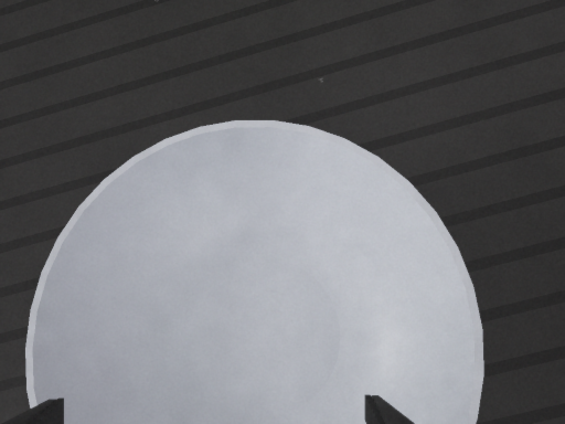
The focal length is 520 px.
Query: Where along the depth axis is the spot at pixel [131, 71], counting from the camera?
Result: 28.1 cm
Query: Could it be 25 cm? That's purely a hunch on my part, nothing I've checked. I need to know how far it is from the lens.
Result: 28.1 cm
